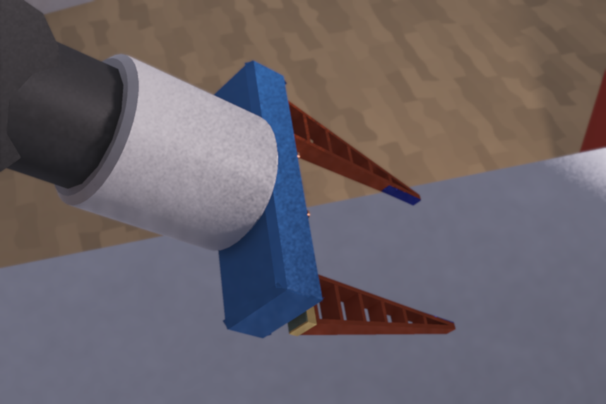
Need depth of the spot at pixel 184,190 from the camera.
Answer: 337 mm
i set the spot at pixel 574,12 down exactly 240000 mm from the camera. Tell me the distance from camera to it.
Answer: About 2872 mm, going by the photo. Is 240000 mm a typo?
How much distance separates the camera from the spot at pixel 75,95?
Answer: 309 mm
